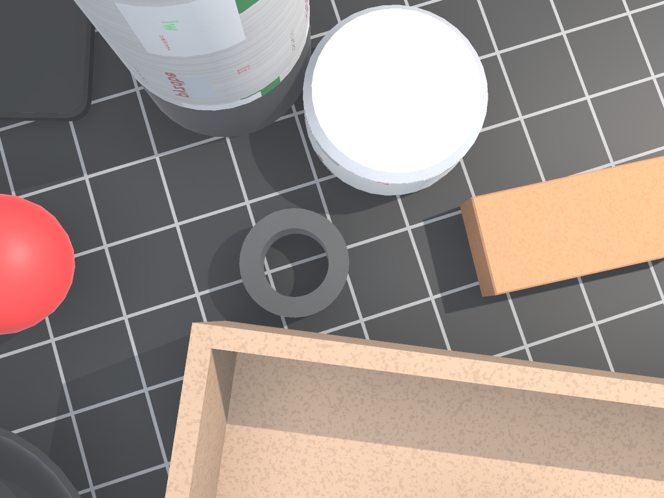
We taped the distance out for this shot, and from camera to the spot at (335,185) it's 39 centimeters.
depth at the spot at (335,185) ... 39 centimeters
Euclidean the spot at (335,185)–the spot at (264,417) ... 15 centimeters
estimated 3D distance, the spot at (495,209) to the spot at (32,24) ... 32 centimeters
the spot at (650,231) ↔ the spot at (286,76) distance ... 23 centimeters
